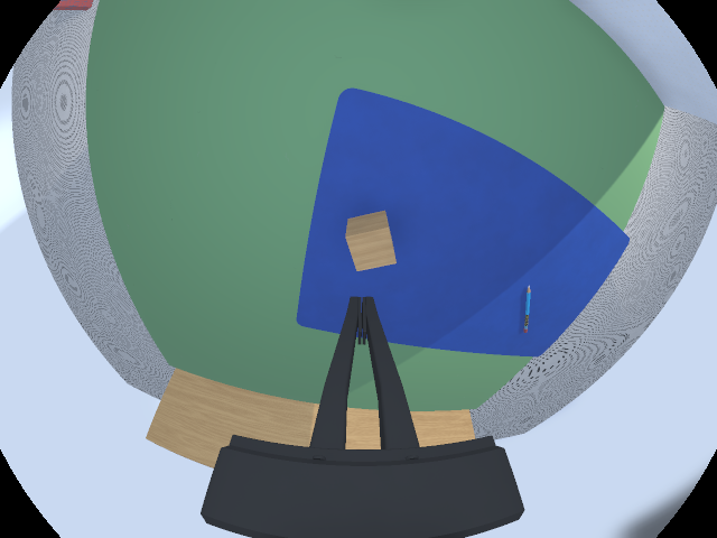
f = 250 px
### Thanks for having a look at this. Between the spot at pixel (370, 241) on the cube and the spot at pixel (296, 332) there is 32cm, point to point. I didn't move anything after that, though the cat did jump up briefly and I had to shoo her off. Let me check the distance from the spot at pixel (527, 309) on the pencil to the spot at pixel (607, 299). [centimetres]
about 300.6cm

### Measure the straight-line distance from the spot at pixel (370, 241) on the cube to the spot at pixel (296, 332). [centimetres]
32cm

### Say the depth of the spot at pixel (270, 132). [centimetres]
about 30.3cm

